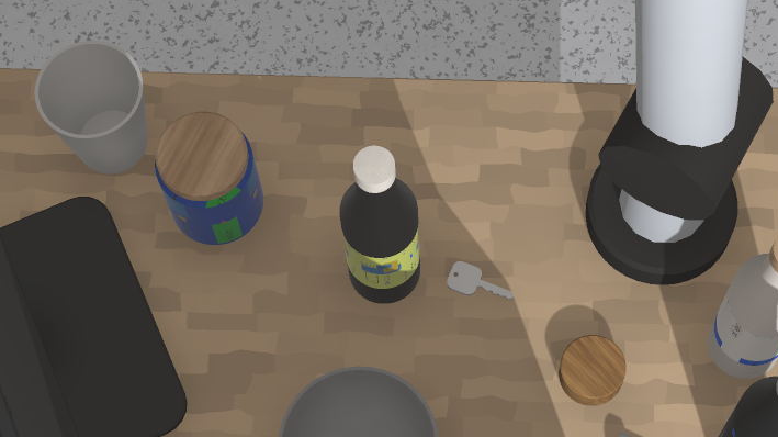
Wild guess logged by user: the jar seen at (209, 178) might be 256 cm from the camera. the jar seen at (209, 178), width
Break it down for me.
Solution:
Distance from the camera ≈ 142.0 cm
Edges: (163, 193), (255, 163)
Apparent size = √((255 - 163)² + (193 - 163)²) = 97 px
Focal length ≈ 1790 px
Real size = distance from the camera × apparent size / focal length = 142.0 × 97 / 1790 = 7.7 cm
